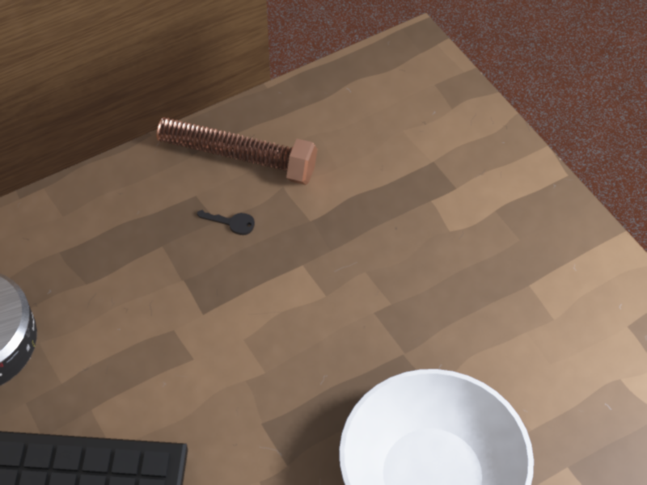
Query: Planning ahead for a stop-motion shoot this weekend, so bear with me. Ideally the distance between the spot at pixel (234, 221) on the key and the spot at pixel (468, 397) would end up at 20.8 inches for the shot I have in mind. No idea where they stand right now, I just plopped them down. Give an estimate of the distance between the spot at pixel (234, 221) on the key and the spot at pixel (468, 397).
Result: 9 inches
